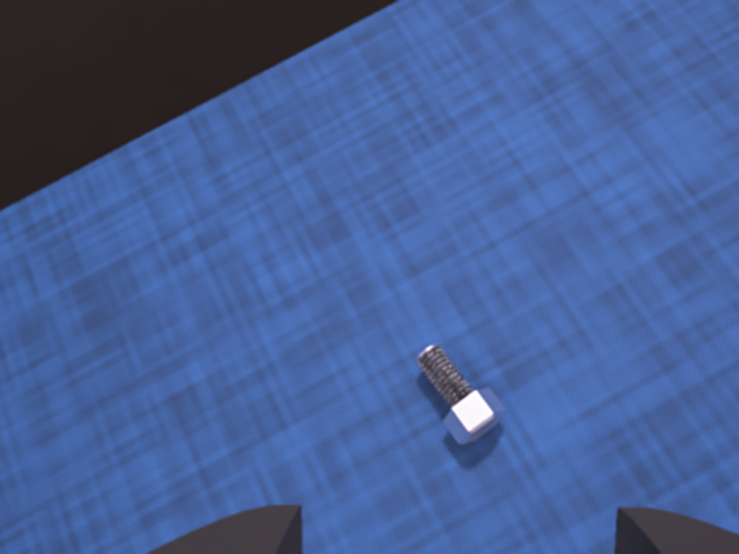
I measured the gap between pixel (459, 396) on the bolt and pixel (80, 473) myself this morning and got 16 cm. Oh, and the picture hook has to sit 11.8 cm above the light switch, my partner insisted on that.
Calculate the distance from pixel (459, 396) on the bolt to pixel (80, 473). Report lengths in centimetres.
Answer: 16 centimetres
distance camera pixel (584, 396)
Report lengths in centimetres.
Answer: 29.4 centimetres
